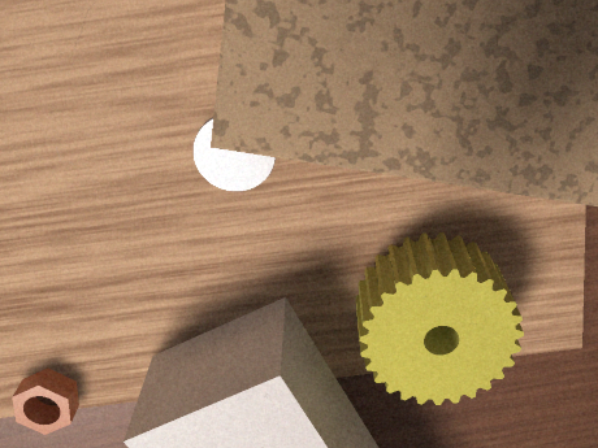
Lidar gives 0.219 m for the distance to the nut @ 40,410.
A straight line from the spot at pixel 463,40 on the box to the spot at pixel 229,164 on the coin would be 0.071 m long.
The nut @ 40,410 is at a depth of 0.219 m.
